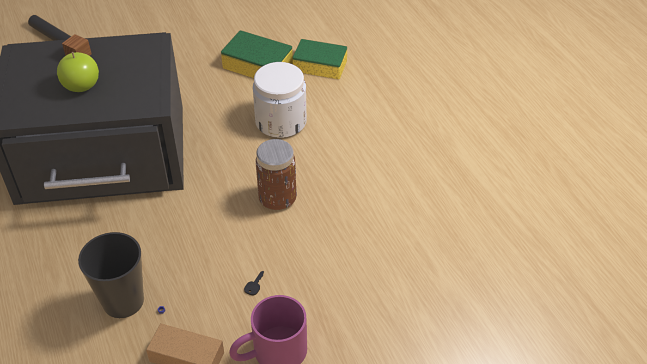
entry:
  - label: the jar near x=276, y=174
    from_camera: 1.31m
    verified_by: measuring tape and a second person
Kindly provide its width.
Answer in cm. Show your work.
Depth ≈ 131.0 cm, as given
Edges: (256, 175), (295, 173)
Size in pixels = √((295 − 256)² + (175 − 173)²) = 39 px
Focal length ≈ 860 px
Physical size = depth × size in pixels / focal length = 131.0 × 39 / 860 = 5.9 cm
